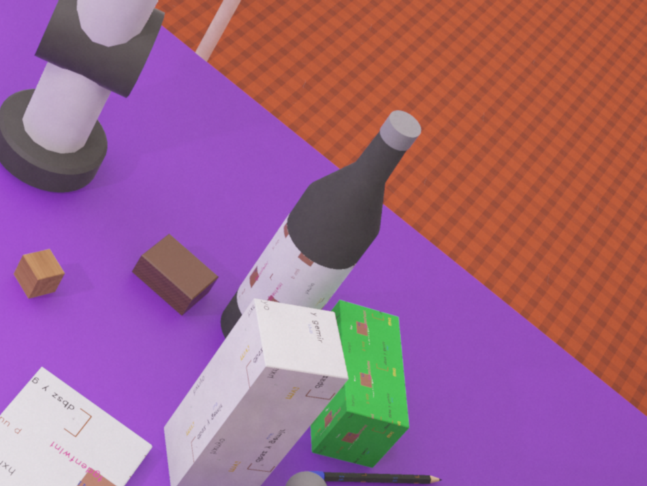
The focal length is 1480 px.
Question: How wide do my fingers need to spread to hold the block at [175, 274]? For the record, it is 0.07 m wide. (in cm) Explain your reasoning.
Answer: Real size = 7.0 cm (from the question)
There's nothing to calculate: the width is 7.0 cm.
